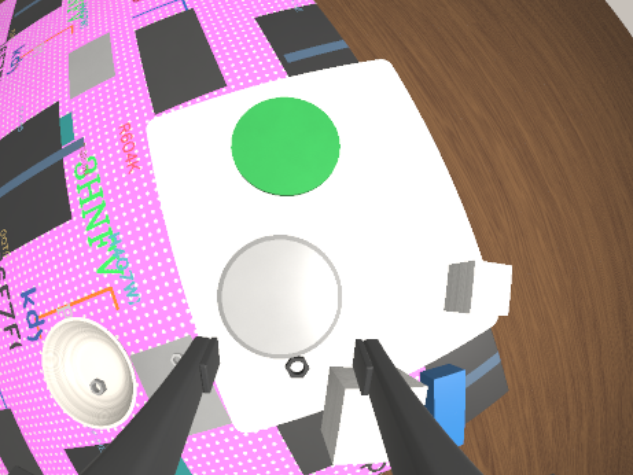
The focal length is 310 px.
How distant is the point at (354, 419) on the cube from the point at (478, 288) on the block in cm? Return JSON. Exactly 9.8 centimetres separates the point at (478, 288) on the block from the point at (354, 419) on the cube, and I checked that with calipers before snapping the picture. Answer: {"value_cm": 9.8}
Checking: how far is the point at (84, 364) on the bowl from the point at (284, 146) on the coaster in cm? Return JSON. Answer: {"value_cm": 19.6}
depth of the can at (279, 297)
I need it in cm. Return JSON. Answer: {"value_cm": 15.3}
